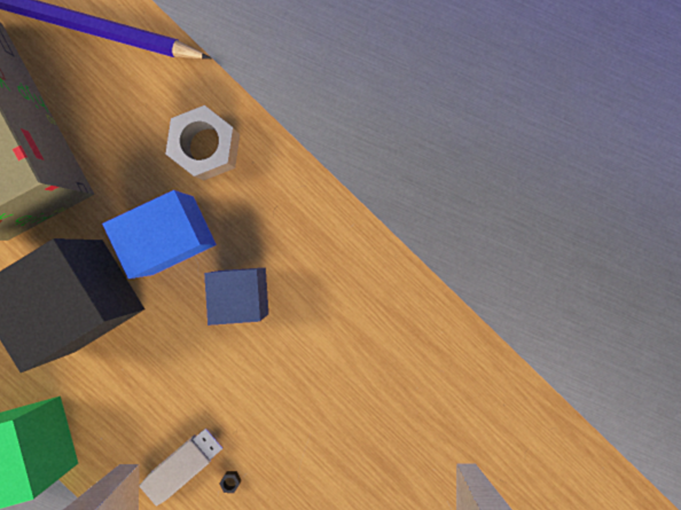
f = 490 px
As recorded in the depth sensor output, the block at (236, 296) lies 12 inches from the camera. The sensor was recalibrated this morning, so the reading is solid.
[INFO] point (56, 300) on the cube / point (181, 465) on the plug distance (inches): 5
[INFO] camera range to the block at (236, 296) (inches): 12
